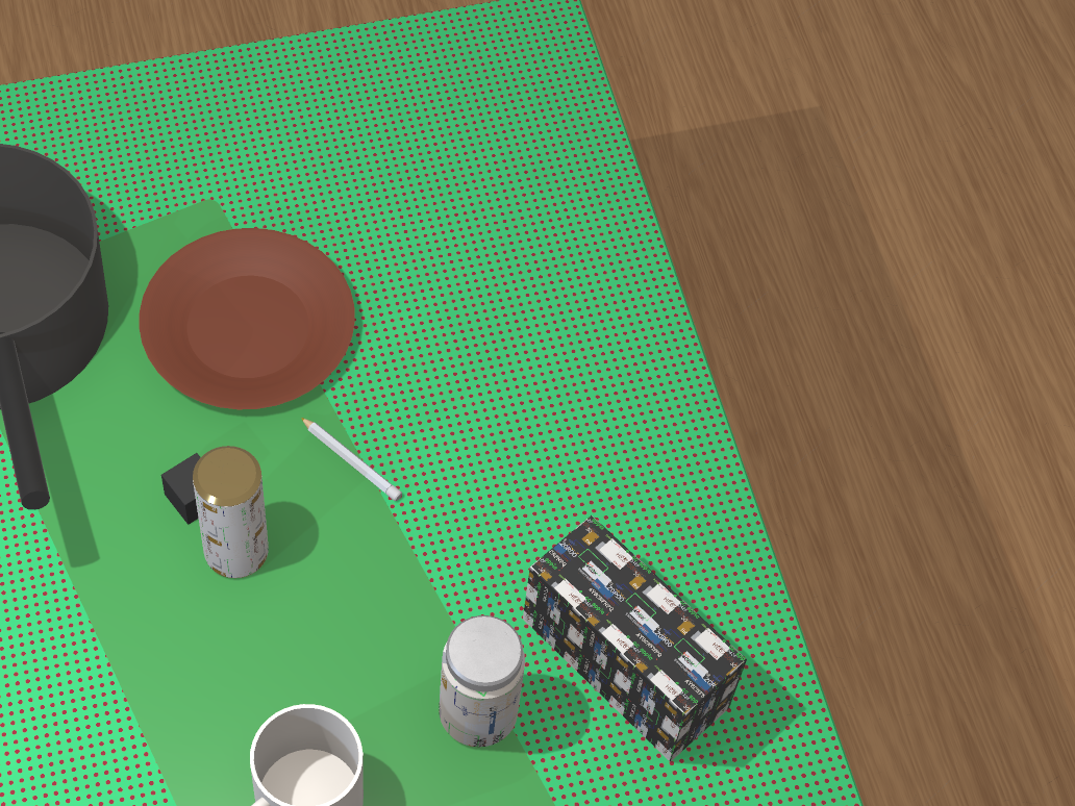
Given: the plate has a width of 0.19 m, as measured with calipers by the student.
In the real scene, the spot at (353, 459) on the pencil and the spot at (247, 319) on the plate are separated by 0.18 m, point to point.
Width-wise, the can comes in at 0.05 m.
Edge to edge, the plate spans 0.19 m.
